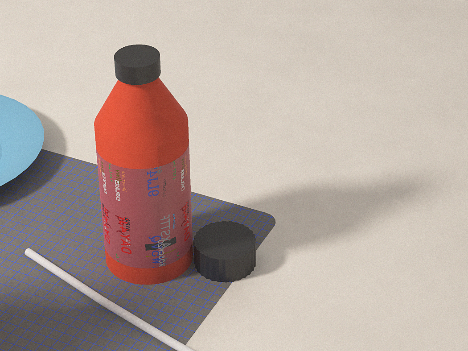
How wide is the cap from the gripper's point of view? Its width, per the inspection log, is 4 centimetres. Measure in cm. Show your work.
Physical size = 4.0 cm (from the question)
Answer: 4.0 cm
